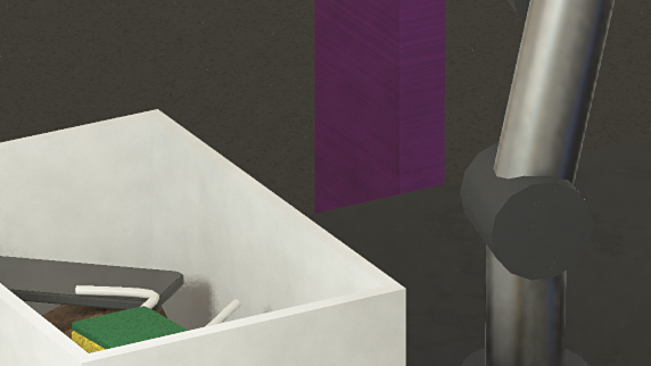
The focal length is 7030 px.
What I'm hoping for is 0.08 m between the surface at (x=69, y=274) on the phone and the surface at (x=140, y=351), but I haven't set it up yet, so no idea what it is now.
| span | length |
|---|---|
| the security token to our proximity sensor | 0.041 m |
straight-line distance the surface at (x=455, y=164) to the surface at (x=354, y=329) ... 2.88 m.
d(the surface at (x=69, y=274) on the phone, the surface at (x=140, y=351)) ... 0.31 m.
